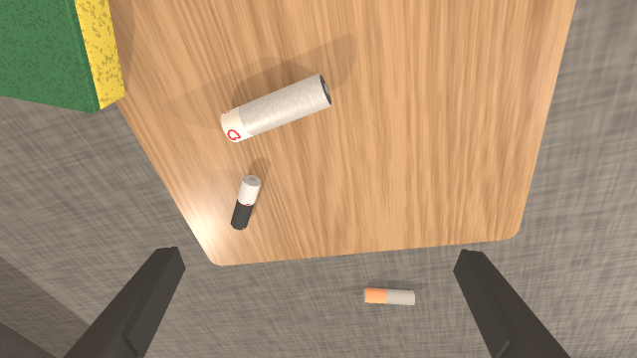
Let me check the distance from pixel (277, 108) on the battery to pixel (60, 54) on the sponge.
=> 116 millimetres.
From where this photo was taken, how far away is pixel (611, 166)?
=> 212 millimetres.
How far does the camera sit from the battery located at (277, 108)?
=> 179 millimetres.
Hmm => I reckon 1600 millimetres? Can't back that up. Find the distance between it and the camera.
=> 179 millimetres.
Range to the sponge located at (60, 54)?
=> 155 millimetres.
